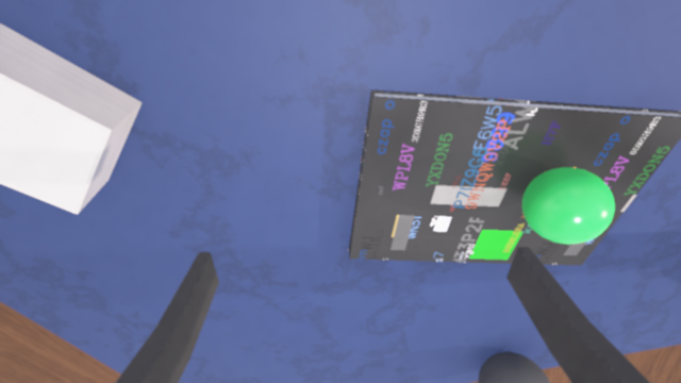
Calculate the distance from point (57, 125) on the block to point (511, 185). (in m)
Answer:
0.24 m.
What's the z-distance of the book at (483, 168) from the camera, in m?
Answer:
0.2 m.
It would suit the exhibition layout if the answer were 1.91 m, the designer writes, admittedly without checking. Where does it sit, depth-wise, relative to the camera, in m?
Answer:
0.2 m.
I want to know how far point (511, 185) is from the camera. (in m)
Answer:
0.21 m.
